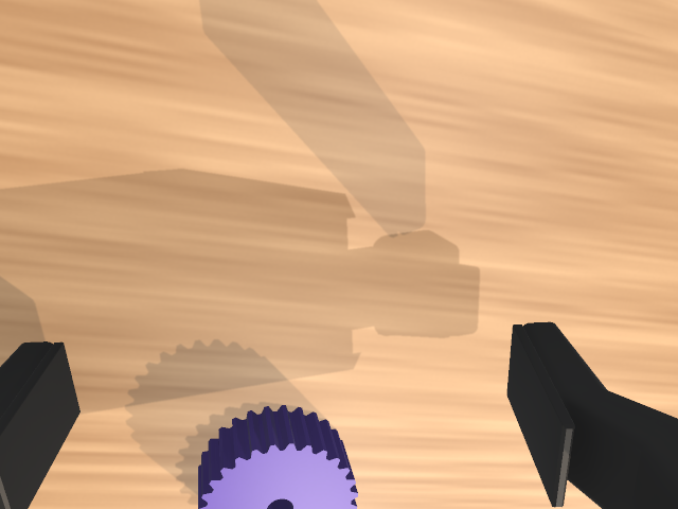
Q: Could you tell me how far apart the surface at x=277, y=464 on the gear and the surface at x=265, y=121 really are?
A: Roughly 6.8 cm
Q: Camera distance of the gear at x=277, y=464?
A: Roughly 13.3 cm
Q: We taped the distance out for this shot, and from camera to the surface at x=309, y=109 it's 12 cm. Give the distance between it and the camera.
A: 12 cm
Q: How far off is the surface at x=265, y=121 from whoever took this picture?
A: Roughly 11.9 cm
